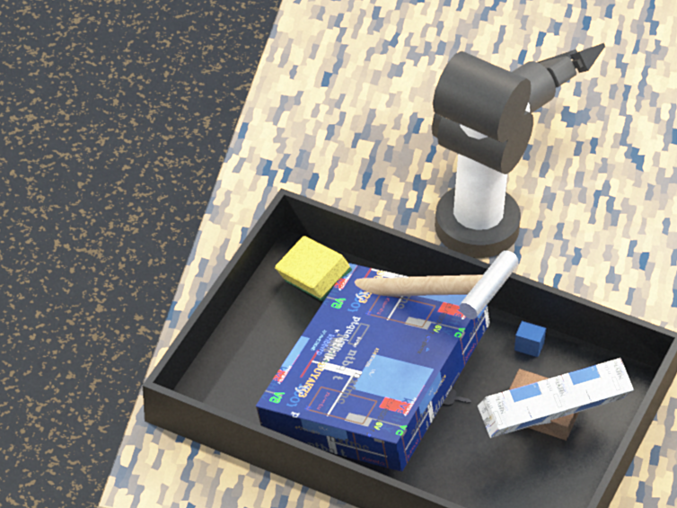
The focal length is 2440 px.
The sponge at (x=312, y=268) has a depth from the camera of 332 centimeters.
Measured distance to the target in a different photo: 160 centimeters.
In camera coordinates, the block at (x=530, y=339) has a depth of 329 centimeters.
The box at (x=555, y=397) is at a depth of 313 centimeters.
